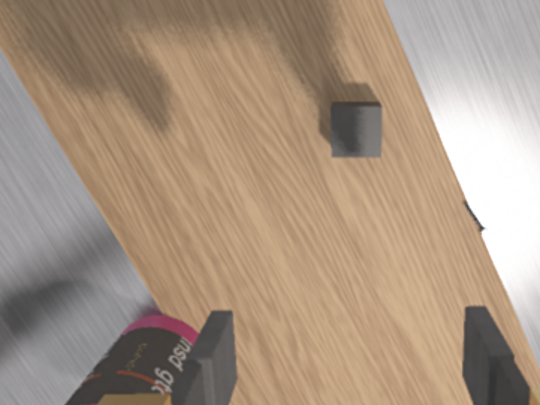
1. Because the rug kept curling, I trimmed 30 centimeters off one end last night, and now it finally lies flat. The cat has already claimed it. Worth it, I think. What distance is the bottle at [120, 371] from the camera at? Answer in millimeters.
307
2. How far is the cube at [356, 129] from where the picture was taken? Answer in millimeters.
287
